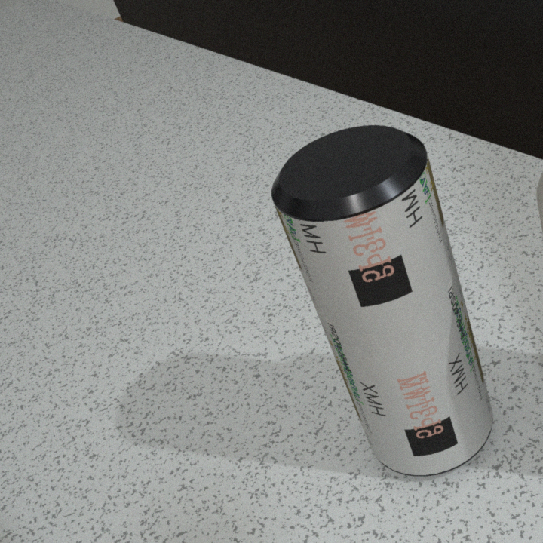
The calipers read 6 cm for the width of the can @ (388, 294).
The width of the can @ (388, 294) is 6 cm.
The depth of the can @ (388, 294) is 32 cm.
